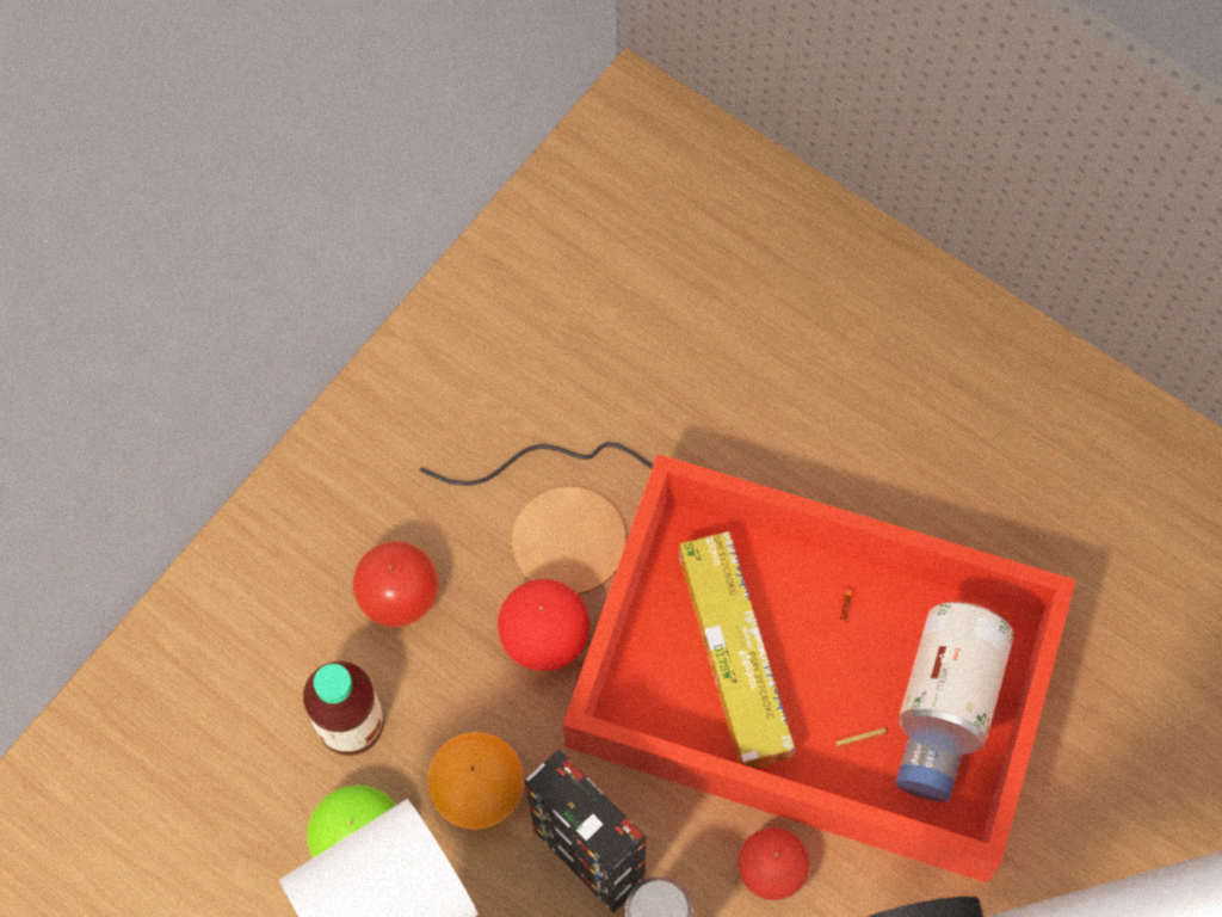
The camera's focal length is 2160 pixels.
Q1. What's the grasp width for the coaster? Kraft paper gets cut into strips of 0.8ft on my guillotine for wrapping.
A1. I'd estimate 0.3ft.

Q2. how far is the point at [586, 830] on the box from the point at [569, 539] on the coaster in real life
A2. Straight line: 1.2ft.

